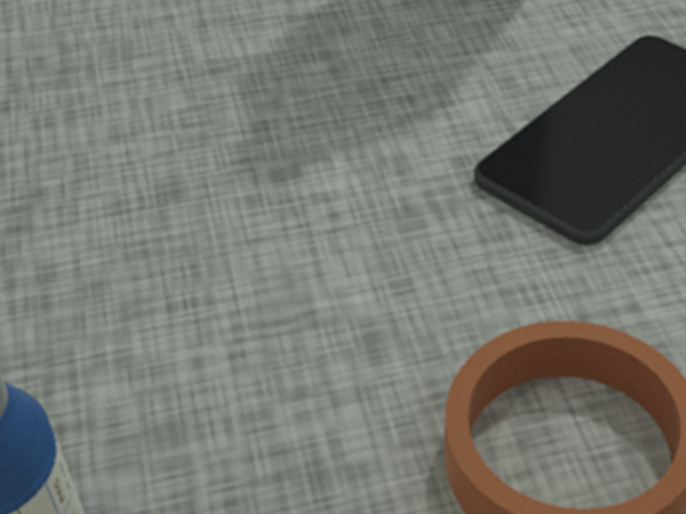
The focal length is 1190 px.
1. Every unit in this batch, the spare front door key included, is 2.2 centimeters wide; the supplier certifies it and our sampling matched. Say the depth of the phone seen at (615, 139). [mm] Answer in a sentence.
The camera sees the phone seen at (615, 139) at a depth of 556 millimeters.
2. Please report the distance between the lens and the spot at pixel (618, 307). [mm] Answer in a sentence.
Relative to the camera, the spot at pixel (618, 307) sits at a depth of 493 millimeters.
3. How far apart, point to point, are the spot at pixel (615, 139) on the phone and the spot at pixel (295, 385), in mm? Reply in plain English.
Straight-line distance, the spot at pixel (615, 139) on the phone to the spot at pixel (295, 385): 199 millimeters.
